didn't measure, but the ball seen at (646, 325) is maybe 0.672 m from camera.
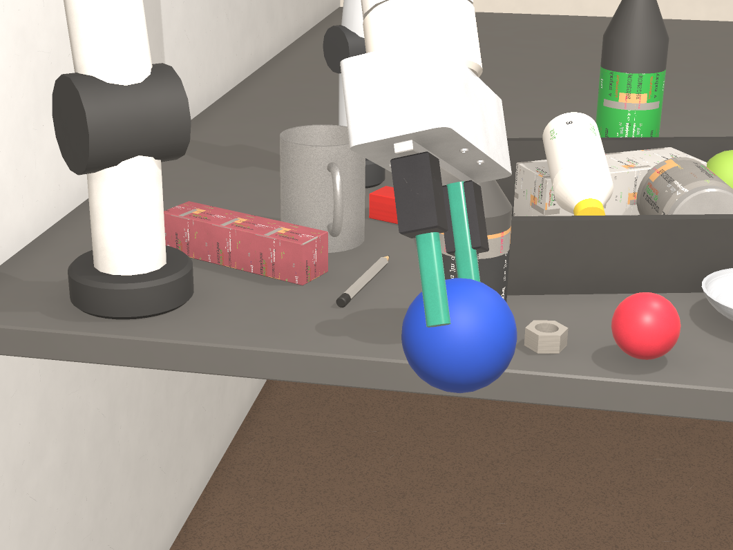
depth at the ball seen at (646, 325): 0.966 m
